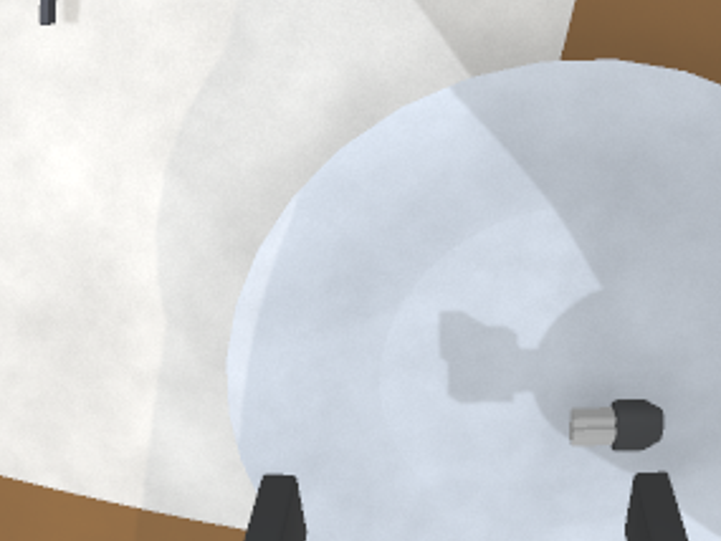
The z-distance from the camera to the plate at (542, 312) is 25.1 centimeters.
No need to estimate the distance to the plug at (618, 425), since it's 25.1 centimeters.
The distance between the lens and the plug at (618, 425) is 25.1 centimeters.
